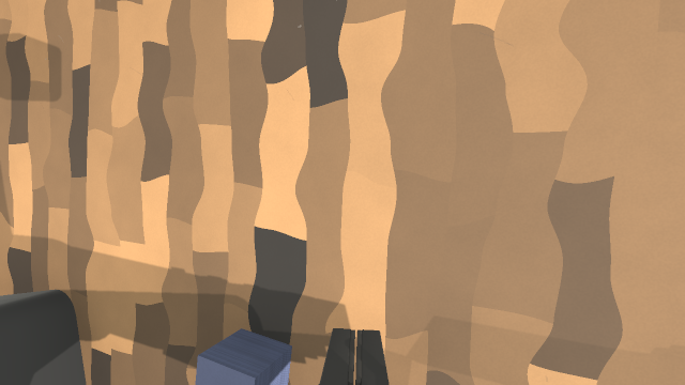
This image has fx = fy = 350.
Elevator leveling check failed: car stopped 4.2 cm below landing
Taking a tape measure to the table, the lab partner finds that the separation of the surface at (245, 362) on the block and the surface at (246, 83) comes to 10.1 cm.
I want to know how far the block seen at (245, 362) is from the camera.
The camera is 12 cm from the block seen at (245, 362).
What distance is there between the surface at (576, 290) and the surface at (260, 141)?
11.3 cm
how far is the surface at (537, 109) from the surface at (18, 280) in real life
26.6 cm
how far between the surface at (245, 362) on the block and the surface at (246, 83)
10.1 cm
